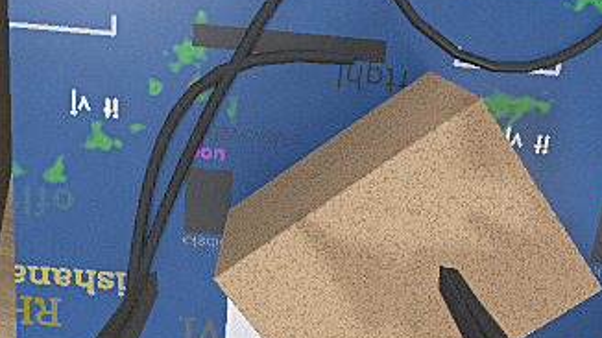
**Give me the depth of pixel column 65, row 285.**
15 inches

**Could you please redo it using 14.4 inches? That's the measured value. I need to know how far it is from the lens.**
14.4 inches

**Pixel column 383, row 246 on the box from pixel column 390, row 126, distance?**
2.4 inches

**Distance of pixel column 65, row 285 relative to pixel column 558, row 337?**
11.6 inches

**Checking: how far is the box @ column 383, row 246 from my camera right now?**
10.6 inches

